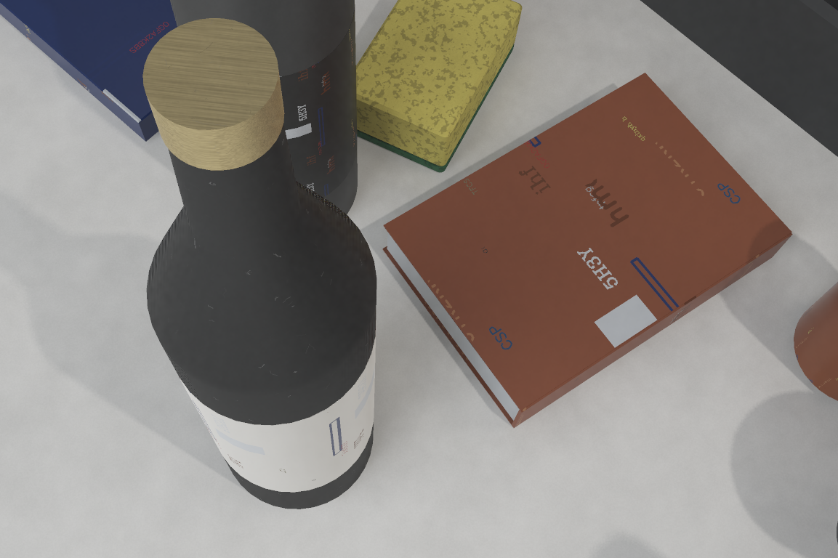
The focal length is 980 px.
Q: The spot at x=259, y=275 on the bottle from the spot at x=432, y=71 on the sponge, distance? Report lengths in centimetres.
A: 29.2
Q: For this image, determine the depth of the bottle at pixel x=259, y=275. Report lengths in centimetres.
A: 27.3
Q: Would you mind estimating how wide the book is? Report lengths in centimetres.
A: 12.3
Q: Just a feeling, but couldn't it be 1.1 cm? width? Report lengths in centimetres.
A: 12.3
